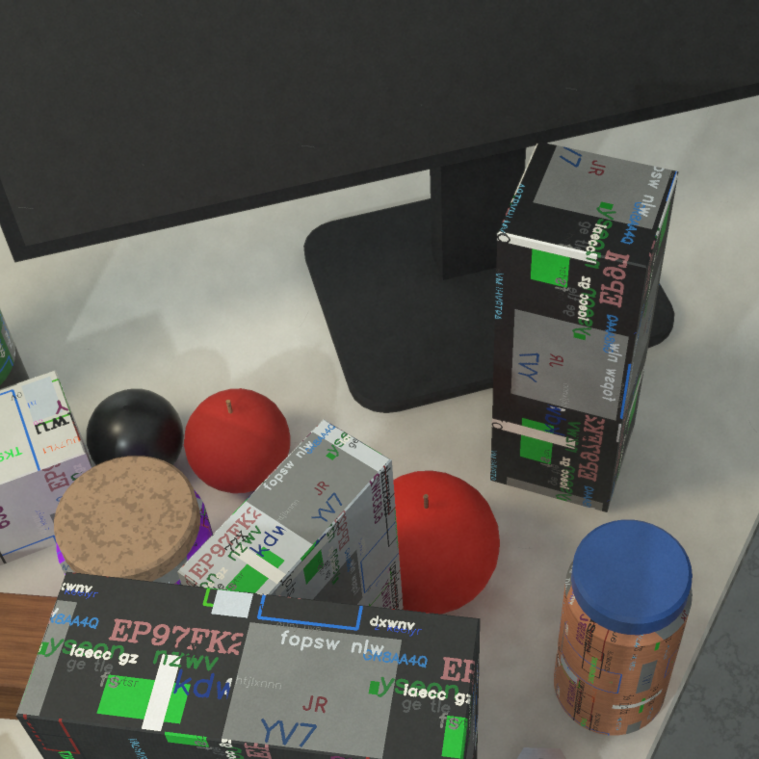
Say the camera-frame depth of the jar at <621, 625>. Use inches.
23.4 inches

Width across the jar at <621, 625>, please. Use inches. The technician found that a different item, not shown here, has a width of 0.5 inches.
2.2 inches

